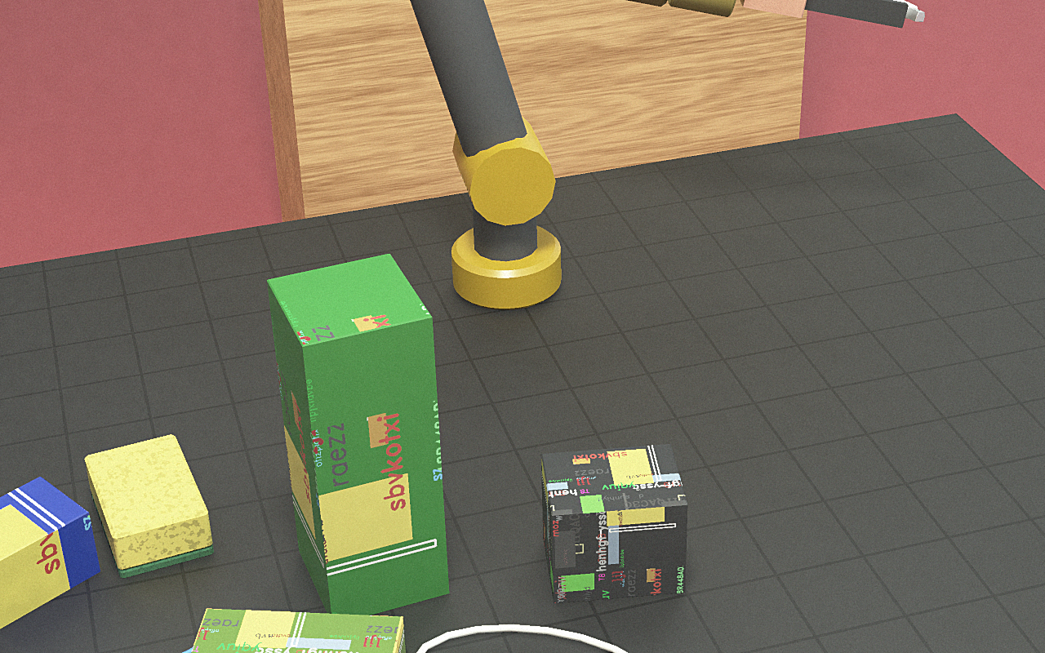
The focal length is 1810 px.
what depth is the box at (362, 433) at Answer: Depth: 1012 millimeters.
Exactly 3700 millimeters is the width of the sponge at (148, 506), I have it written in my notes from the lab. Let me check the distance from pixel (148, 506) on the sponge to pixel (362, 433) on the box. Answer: It's about 187 millimeters.
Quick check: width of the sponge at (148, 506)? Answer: 3700 millimeters can't be right. It looks like about 63 millimeters.
